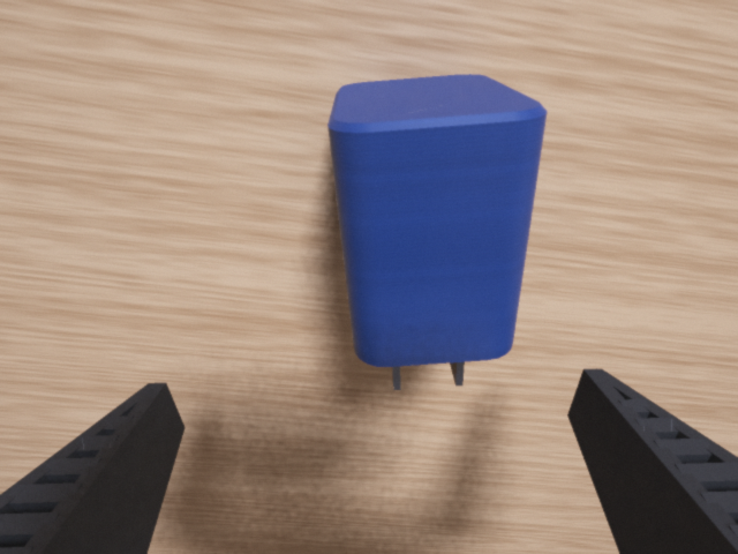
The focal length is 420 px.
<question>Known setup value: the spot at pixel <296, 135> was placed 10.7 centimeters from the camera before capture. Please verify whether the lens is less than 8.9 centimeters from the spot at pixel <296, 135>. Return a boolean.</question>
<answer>false</answer>
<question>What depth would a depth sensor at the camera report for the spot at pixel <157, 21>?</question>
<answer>approx. 9.3 centimeters</answer>
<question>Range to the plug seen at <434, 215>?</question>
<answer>approx. 6.9 centimeters</answer>
